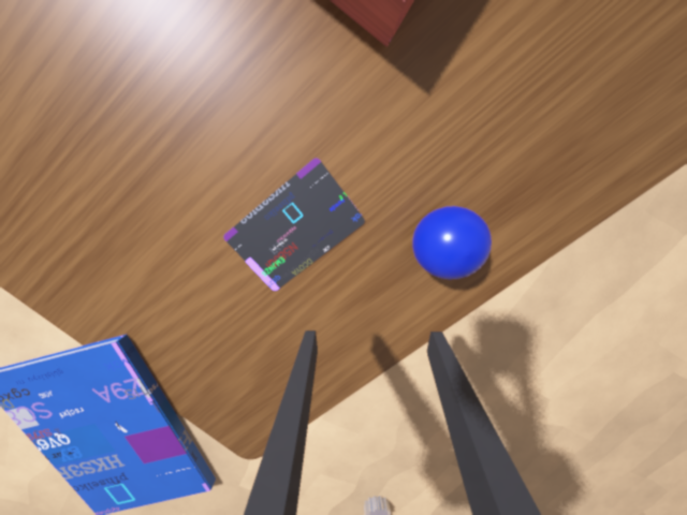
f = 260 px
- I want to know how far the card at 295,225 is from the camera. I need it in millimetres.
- Somewhere near 177 mm.
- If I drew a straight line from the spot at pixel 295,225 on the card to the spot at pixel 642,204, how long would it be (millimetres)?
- Around 247 mm.
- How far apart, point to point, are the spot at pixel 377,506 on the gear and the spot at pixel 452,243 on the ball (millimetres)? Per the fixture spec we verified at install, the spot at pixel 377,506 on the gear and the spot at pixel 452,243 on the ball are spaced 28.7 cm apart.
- It comes to 287 mm.
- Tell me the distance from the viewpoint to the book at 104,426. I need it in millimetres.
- That's 214 mm.
